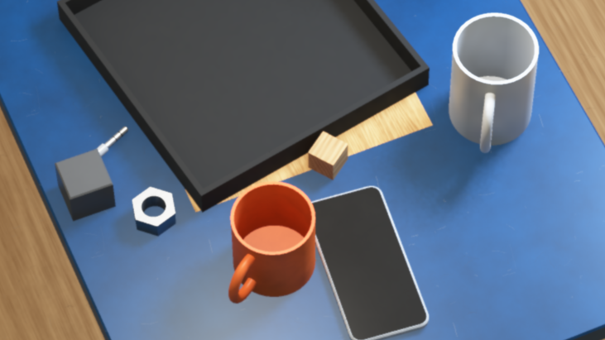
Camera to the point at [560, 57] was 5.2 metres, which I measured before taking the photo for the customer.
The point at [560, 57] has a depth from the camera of 5.2 metres.
